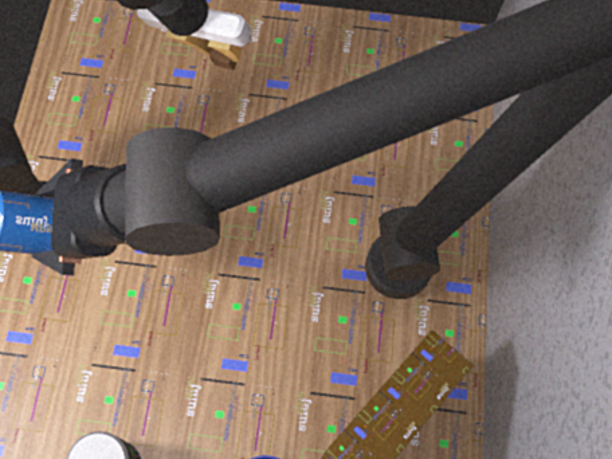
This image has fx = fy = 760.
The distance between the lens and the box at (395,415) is 33 inches.
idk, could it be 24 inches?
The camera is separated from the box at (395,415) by 33 inches.
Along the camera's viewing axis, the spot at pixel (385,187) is 45 inches out.
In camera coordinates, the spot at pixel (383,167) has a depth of 46 inches.
